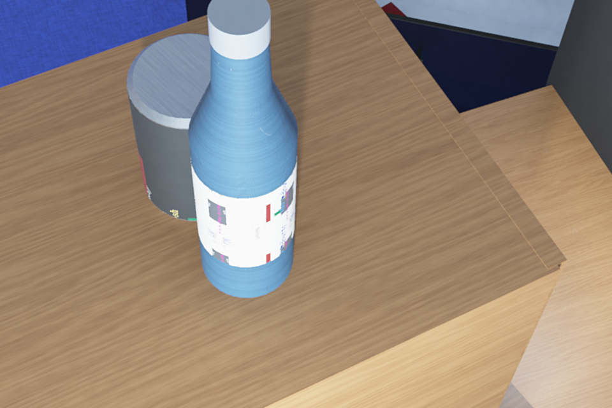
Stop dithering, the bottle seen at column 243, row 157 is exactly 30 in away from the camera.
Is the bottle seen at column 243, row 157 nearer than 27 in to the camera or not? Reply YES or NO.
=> NO
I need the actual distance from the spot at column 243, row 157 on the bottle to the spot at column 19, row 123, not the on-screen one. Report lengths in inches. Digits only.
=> 14
